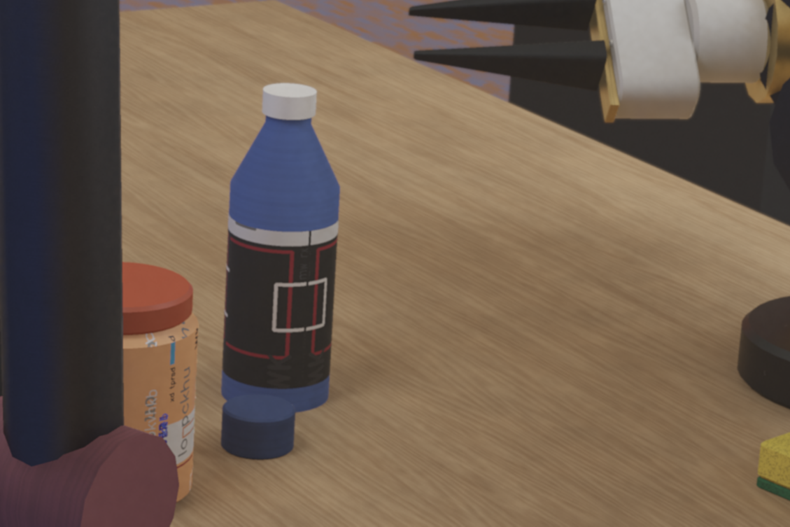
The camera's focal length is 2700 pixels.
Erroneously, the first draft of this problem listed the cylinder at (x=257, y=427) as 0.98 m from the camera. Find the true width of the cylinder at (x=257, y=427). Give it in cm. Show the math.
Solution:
Distance from the camera ≈ 147.4 cm
Edges: (222, 425), (294, 428)
Span in the image = √((294 − 222)² + (428 − 425)²) = 72 px
Real span = distance from the camera × span in the image ÷ focal length = 147.4 × 72 ÷ 2700 = 3.9 cm
